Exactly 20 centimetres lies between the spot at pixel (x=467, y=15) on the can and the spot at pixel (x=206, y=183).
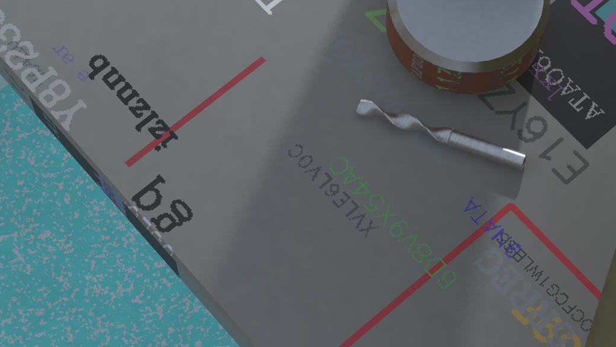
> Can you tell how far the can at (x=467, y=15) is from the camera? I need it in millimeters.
About 1075 millimetres.
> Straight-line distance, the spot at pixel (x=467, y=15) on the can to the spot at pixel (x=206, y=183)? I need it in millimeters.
200 millimetres.
